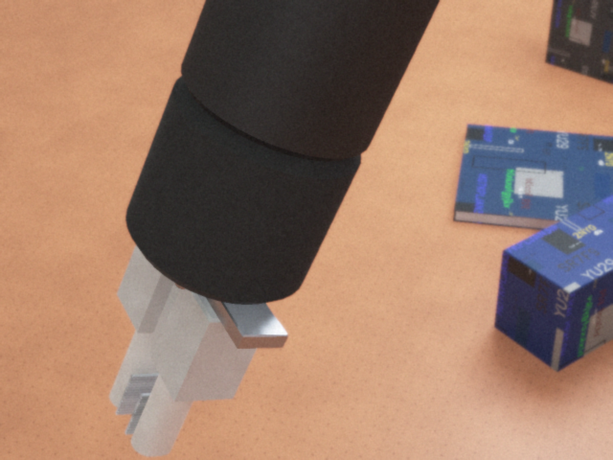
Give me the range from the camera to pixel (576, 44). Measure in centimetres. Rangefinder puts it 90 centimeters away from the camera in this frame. 90 centimeters
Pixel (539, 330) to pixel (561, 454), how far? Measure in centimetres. 7.7 centimeters
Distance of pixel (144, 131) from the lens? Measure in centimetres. 84 centimeters
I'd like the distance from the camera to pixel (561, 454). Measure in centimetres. 56.4 centimeters
